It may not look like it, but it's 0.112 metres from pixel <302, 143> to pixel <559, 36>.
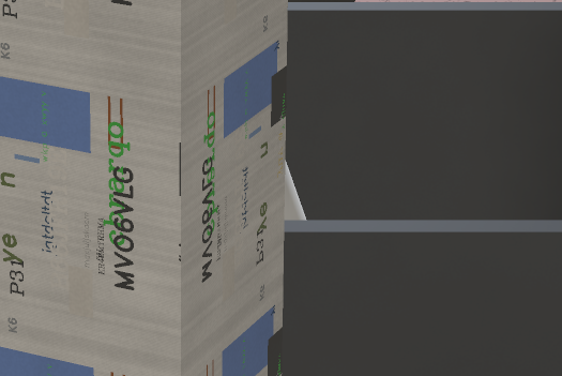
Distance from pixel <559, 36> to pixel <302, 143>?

0.112 metres

